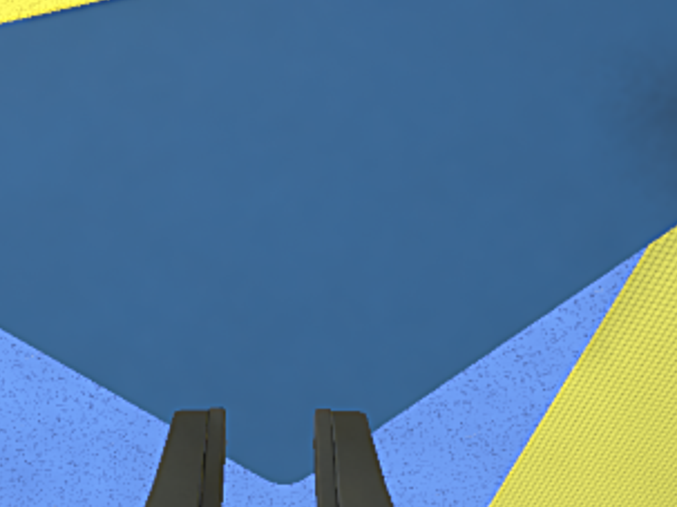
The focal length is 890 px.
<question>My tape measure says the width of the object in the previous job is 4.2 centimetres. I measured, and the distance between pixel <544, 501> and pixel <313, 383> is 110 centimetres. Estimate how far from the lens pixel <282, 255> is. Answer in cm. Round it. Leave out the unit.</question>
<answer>39</answer>
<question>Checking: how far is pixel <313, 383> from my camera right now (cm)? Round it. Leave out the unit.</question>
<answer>44</answer>
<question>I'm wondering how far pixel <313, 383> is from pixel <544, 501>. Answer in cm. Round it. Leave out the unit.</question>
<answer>110</answer>
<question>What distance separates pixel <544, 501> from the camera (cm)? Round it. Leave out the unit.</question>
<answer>144</answer>
